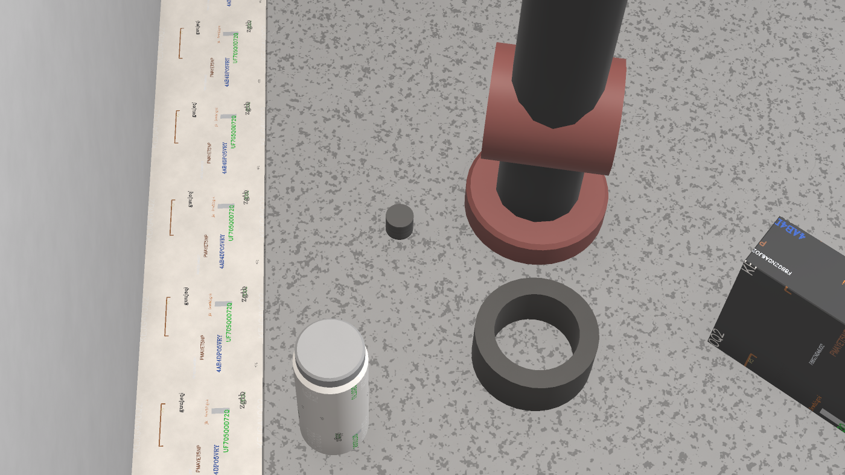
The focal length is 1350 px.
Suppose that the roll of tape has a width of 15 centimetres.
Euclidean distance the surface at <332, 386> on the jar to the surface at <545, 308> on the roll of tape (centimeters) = 36
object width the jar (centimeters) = 8.2
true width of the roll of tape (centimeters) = 15
